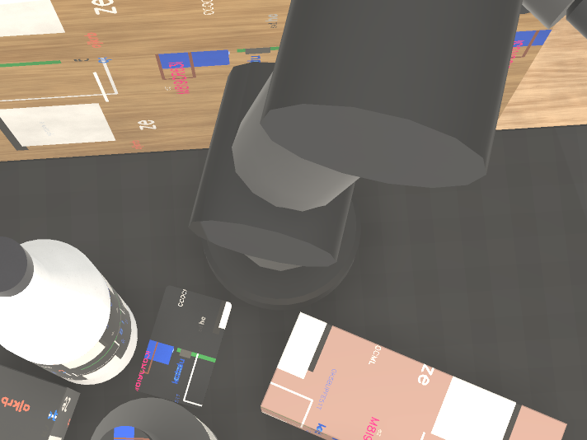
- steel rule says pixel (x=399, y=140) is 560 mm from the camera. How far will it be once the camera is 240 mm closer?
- 320 mm
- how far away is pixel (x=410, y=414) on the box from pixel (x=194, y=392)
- 213 mm
